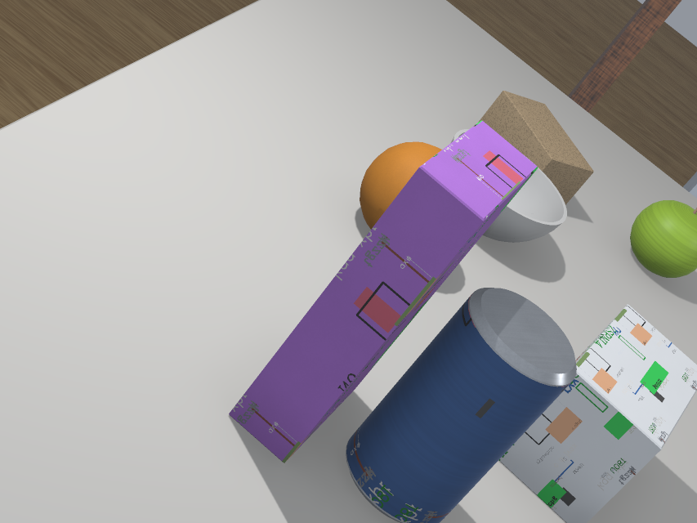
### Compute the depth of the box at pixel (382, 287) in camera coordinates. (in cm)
~66.5cm

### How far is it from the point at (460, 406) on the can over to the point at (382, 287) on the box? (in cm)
~7.6cm

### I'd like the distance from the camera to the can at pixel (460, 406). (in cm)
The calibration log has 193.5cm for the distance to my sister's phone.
~69.2cm

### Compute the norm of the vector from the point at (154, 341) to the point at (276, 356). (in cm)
~7.3cm

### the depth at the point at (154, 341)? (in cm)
~73.1cm

